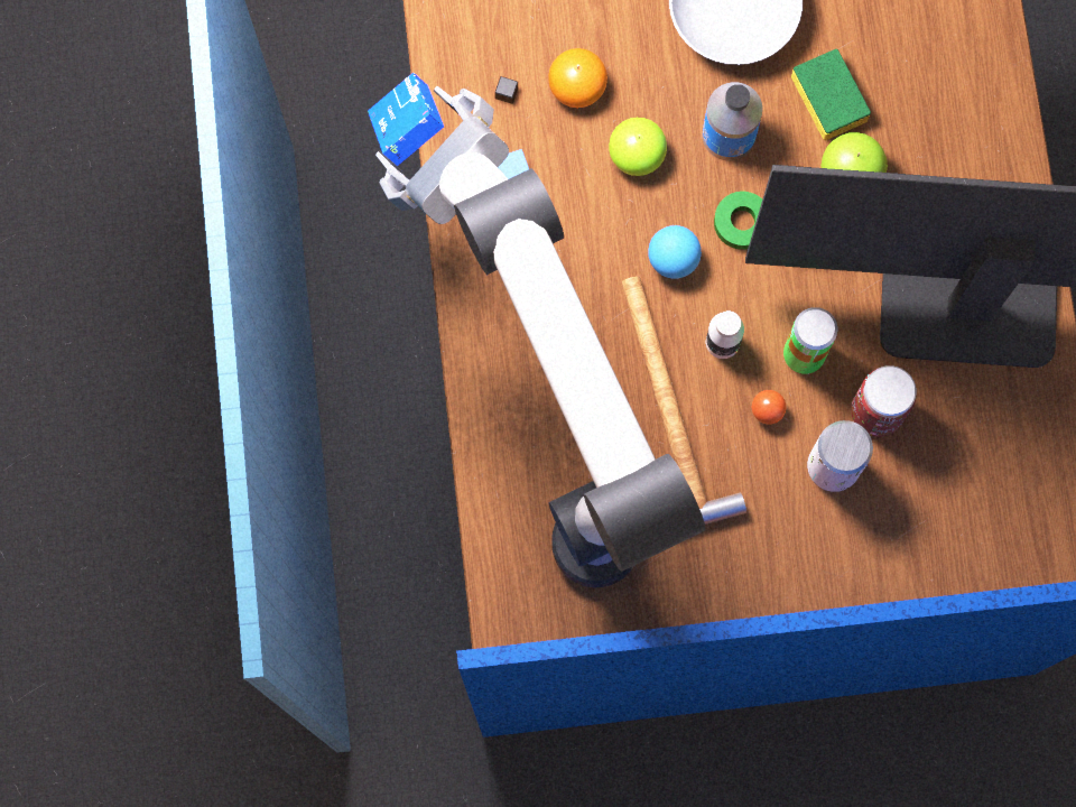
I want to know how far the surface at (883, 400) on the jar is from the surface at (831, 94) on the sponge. approx. 0.43 m
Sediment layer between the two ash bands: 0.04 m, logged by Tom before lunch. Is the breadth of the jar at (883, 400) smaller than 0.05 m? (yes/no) no
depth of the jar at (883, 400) approx. 2.79 m
